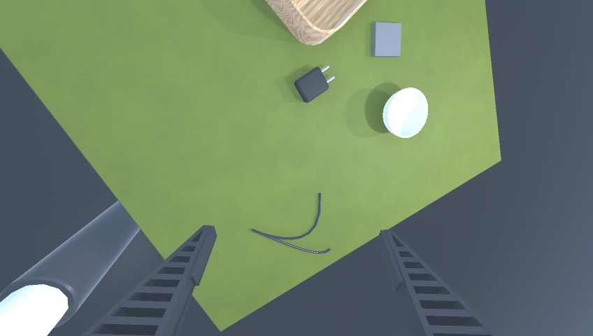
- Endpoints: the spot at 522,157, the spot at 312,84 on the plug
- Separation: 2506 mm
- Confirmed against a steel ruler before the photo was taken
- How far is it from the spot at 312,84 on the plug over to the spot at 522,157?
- I get 2506 mm.
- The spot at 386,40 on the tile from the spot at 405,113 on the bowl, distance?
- I get 167 mm.
